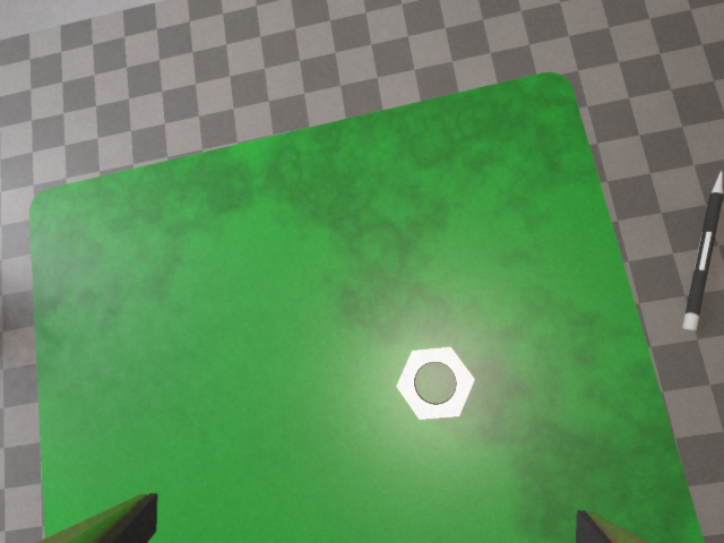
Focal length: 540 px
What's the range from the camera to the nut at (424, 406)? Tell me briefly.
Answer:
Looks like 30.8cm.
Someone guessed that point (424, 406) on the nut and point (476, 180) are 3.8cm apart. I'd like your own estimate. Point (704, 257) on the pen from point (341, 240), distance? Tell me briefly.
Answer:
Roughly 21.6cm in a straight line.
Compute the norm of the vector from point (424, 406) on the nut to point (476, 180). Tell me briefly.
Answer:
Straight line: 14.7cm.
